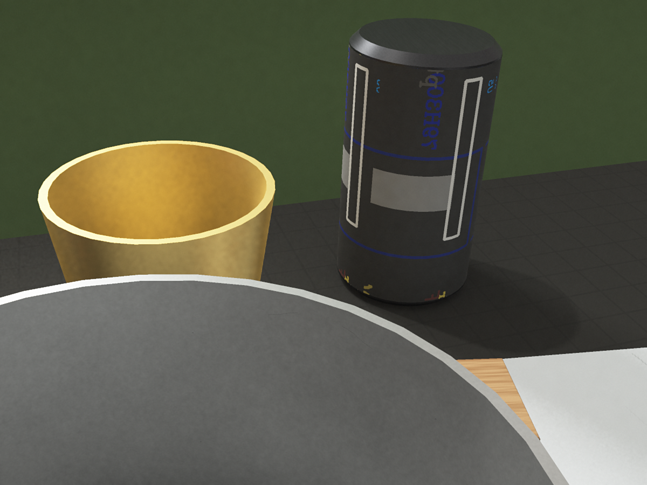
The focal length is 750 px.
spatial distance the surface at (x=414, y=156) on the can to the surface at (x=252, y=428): 0.14 m
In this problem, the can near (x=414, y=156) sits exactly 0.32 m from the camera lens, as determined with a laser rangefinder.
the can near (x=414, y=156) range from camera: 0.32 m
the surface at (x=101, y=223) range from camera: 0.3 m
